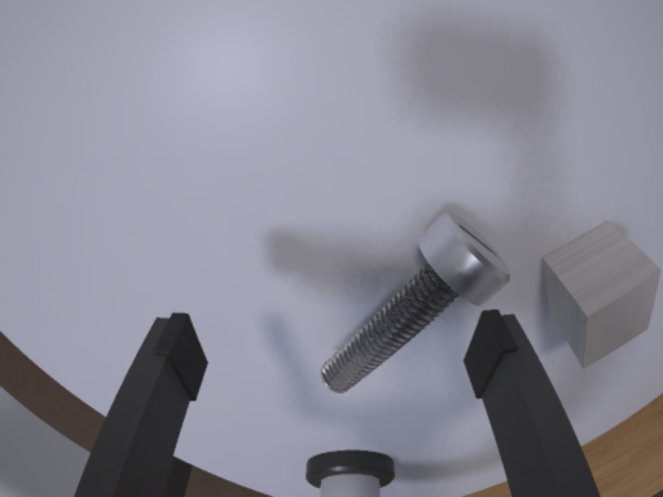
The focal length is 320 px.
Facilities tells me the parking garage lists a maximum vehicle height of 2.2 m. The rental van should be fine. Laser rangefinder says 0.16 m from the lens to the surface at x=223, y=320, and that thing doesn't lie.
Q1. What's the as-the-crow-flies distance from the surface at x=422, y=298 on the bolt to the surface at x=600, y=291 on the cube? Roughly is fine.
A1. 0.08 m

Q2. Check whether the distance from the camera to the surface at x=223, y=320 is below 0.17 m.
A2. yep

